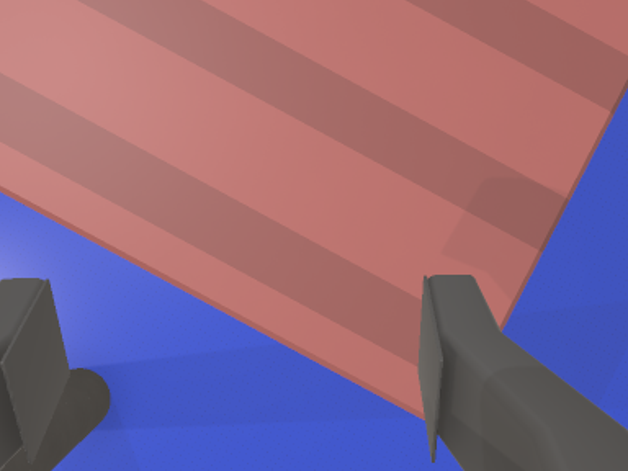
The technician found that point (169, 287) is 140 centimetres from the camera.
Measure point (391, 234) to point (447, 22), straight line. 8.7 centimetres
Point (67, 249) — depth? 139.4 centimetres
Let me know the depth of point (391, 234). 30.2 centimetres
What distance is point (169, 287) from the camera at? 140 centimetres
